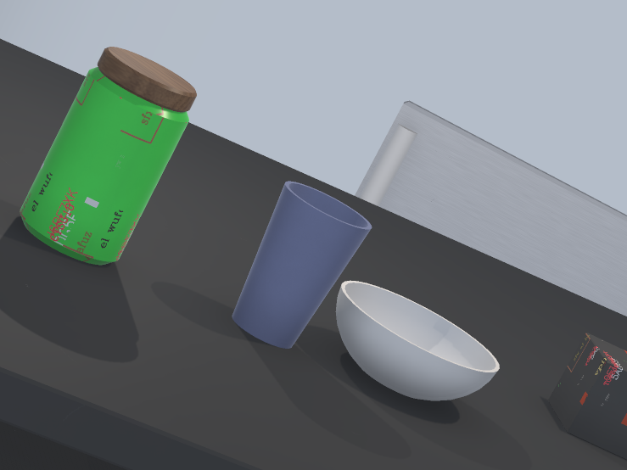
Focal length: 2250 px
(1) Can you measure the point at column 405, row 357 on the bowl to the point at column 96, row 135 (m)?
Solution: 0.27
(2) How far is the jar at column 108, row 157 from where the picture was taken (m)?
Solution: 1.51
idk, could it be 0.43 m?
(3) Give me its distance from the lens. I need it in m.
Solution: 1.51
